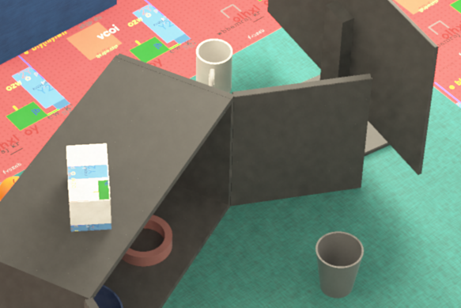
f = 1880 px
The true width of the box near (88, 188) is 0.2 ft.
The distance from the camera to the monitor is 11.1 ft.
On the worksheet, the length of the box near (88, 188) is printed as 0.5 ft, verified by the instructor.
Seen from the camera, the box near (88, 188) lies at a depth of 10.7 ft.
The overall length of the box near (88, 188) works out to 0.5 ft.
